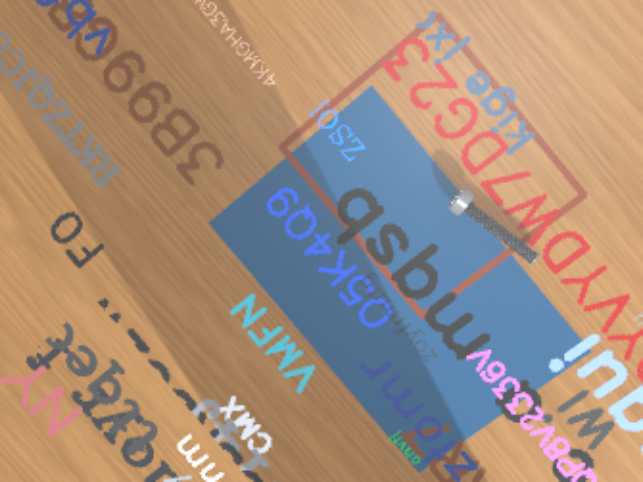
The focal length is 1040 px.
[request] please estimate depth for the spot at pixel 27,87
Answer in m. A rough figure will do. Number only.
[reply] 0.39
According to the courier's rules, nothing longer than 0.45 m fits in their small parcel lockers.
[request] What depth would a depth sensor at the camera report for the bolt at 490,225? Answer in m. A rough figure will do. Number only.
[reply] 0.37
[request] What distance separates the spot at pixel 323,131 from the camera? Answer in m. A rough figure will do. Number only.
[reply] 0.38
